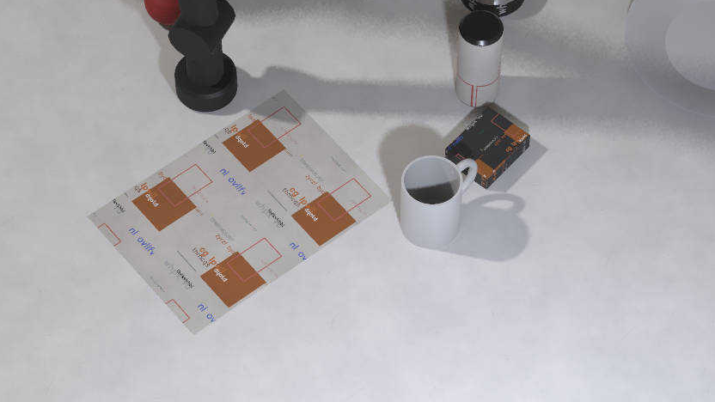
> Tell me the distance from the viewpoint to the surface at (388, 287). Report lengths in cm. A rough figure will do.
317 centimeters
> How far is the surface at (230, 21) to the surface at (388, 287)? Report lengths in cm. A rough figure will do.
37 centimeters
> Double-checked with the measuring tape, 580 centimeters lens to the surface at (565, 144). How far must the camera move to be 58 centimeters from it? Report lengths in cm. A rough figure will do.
522 centimeters
